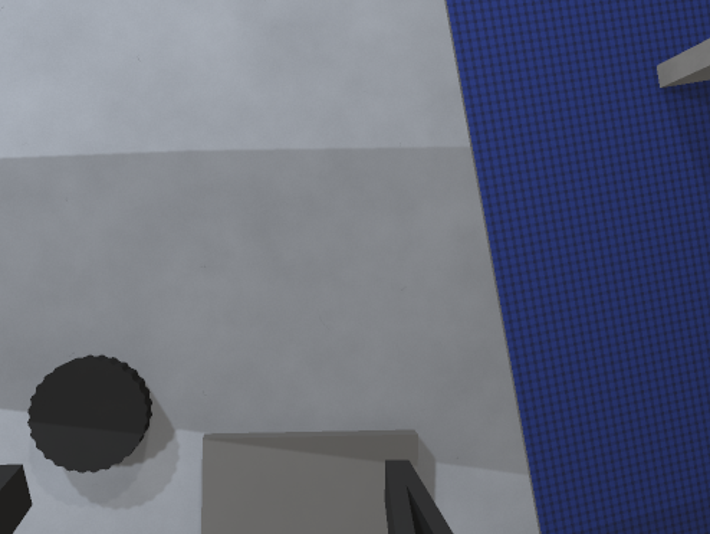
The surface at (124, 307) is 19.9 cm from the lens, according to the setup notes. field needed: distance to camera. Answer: 19.9 cm
